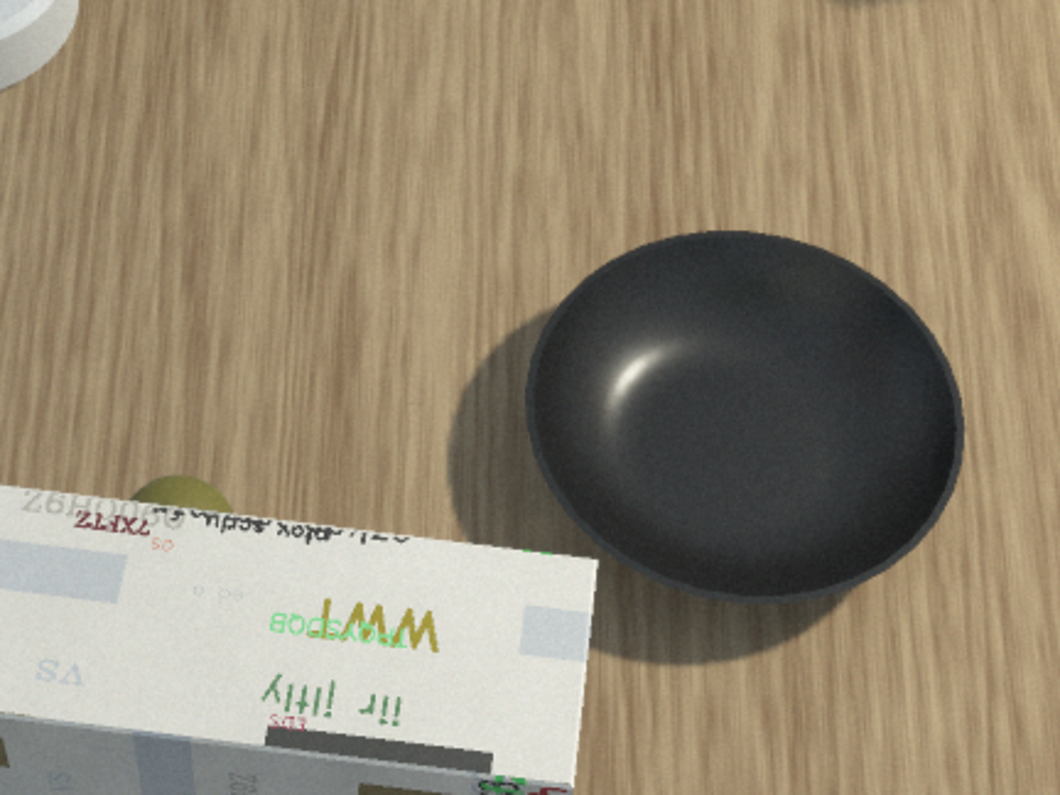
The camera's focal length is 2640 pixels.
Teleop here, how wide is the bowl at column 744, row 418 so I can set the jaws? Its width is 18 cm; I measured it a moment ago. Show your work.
True size ≈ 18.0 cm (your figure)
No estimate is needed, so the answer is 18.0 cm.
